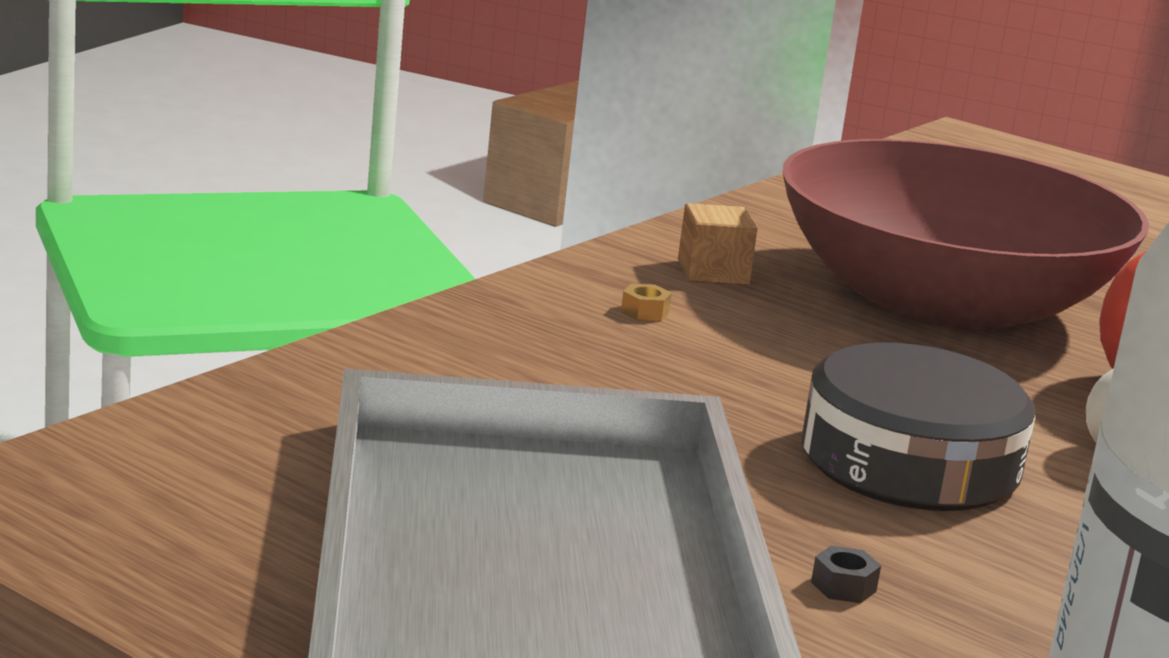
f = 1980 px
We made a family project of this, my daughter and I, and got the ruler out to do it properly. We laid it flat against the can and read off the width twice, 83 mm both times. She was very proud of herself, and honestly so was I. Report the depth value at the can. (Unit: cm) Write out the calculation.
Physical span = 8.3 cm, as given
Edge pixels: (806, 408), (1029, 445)
Span in the image = sqrt((1029 - 806)^2 + (445 - 408)^2) = 226 px
Depth = focal length * physical span / span in the image = 1980 * 8.3 / 226 = 72.7 cm
